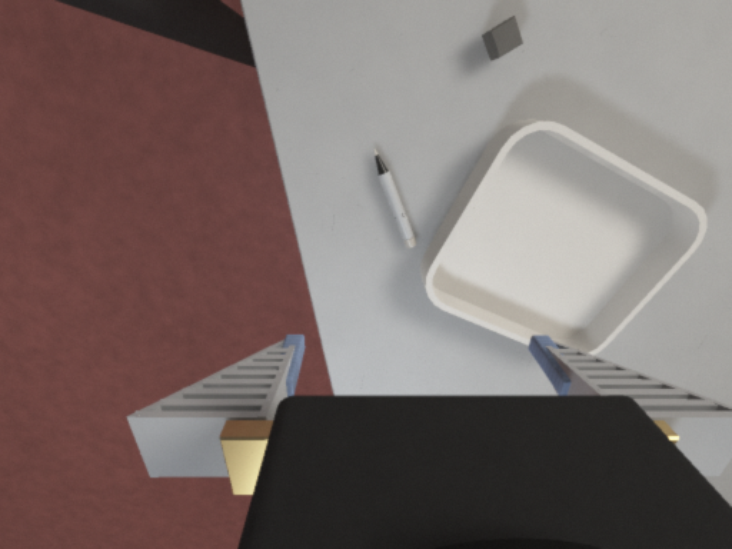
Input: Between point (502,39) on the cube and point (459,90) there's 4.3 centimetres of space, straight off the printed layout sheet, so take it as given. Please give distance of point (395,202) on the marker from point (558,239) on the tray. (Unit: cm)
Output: 16.1
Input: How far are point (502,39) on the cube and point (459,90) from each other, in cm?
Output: 4.3
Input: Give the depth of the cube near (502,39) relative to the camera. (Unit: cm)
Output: 25.1
